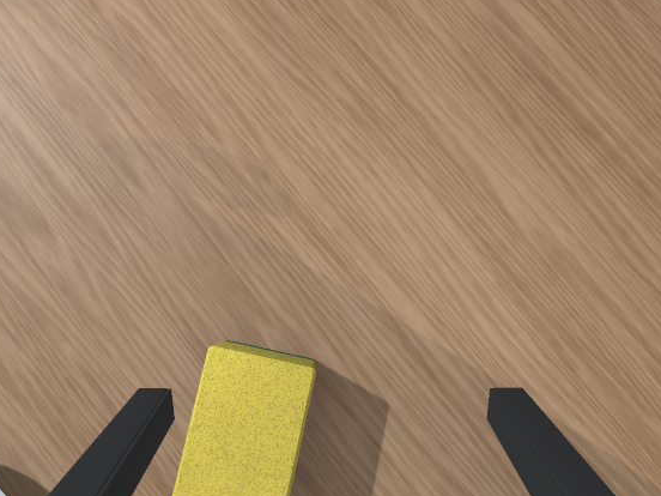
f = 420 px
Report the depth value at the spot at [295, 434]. 25.5 centimeters.
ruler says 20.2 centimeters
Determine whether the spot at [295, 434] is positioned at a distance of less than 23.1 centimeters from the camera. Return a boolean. True
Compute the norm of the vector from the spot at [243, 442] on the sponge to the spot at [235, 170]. 15 centimeters.
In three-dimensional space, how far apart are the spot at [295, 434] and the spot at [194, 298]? 9.5 centimeters.
